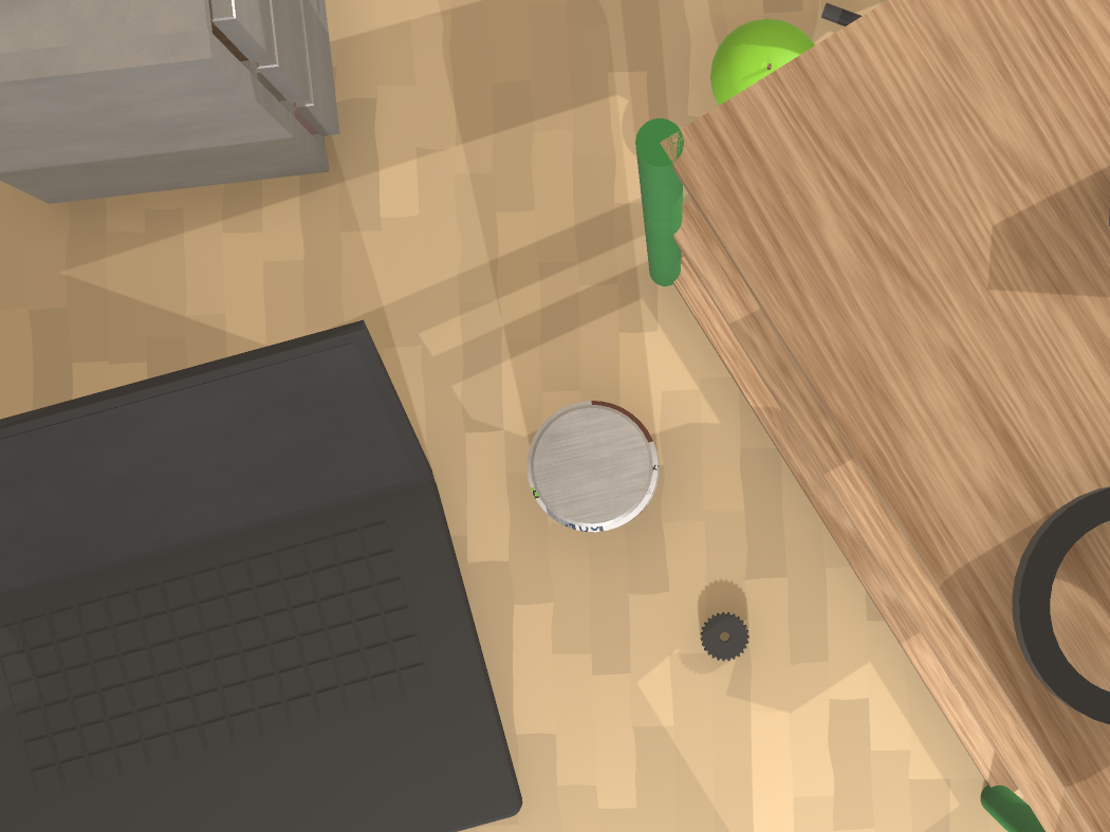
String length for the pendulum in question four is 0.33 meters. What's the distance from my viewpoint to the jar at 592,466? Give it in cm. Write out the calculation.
Actual size ≈ 7.8 cm
Edges: (531, 486), (653, 445)
Size in pixels = √((653 − 531)² + (486 − 445)²) = 129 px
Focal length ≈ 2720 px
Depth = focal length × actual size / size in pixels = 2720 × 7.8 / 129 = 164.5 cm
